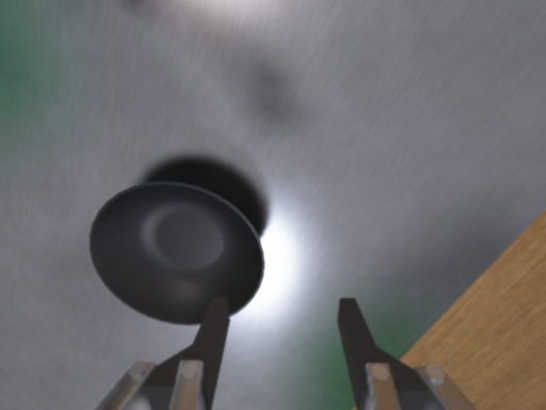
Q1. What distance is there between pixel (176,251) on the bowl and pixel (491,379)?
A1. About 227.6 cm

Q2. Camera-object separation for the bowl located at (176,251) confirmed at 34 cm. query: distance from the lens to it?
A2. 34 cm

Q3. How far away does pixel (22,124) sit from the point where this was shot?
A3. About 28.2 cm

